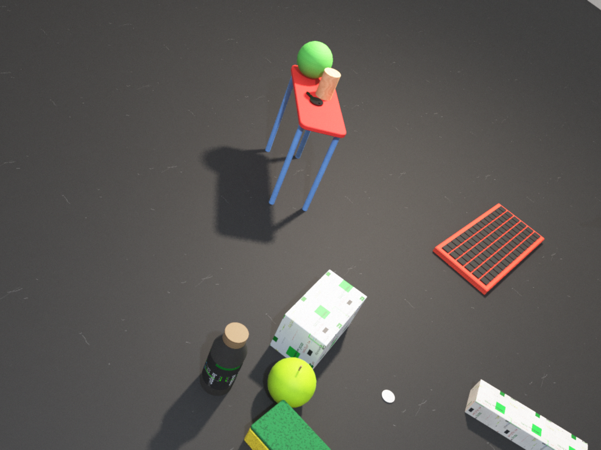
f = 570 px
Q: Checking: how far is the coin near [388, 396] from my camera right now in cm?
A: About 84.2 centimeters
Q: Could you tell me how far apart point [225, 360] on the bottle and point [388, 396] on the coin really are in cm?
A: About 27.7 centimeters
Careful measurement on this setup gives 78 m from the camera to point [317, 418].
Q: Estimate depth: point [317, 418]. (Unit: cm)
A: That 78 m doesn't fit this picture. I'd estimate 77.9 centimeters.
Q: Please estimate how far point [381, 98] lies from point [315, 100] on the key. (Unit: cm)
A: About 59.5 centimeters
